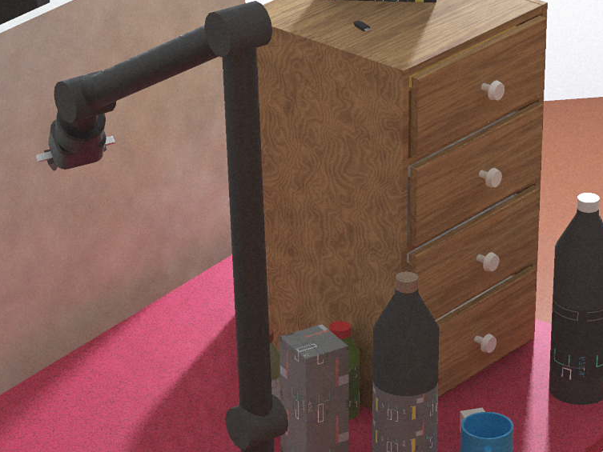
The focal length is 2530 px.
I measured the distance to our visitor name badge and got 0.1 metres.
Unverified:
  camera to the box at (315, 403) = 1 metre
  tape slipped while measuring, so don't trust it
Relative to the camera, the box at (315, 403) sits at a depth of 3.4 metres.
